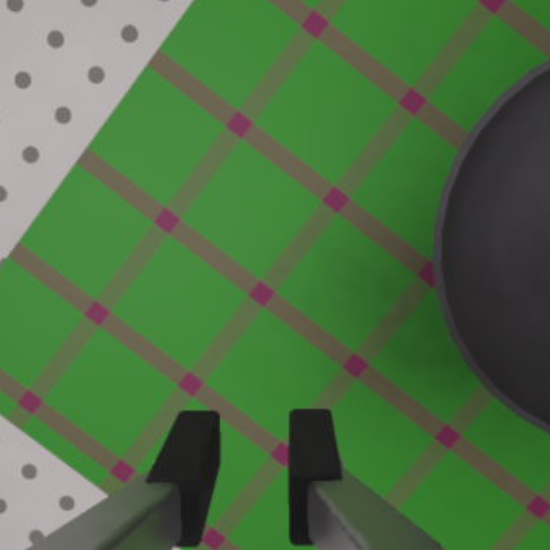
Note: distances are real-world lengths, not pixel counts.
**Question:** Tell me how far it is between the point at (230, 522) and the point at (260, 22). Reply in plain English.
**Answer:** They're about 214 millimeters apart.

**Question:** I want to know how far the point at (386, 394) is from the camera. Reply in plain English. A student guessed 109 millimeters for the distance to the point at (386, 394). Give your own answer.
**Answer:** I'd estimate 274 millimeters.

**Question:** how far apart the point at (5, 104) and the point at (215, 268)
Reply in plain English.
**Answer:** 111 millimeters or so.

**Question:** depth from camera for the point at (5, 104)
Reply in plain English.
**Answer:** It's 263 millimeters away.

